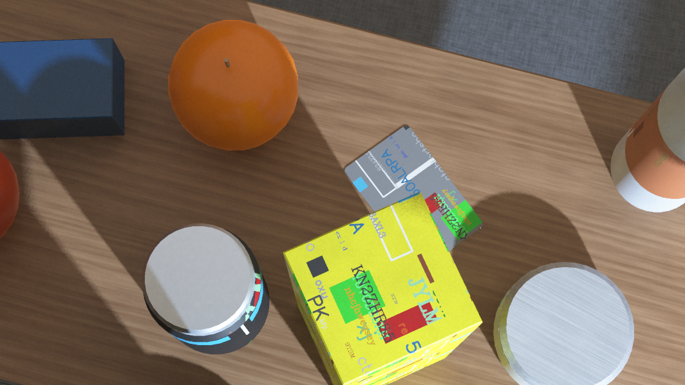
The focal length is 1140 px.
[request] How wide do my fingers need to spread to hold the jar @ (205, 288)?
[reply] Approximately 65 millimeters
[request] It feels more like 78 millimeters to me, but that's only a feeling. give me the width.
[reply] Approximately 65 millimeters
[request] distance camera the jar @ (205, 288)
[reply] Approximately 638 millimeters
